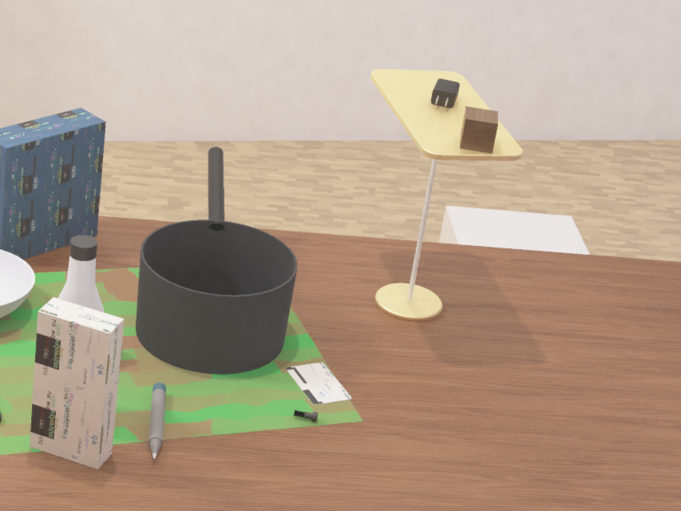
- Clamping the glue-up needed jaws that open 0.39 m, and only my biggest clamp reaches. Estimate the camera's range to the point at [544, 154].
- 5.05 m or so.
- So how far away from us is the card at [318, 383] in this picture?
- I'd say 2.07 m.
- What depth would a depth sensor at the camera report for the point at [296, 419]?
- About 1.99 m.
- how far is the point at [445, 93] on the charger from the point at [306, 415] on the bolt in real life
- Around 0.47 m.
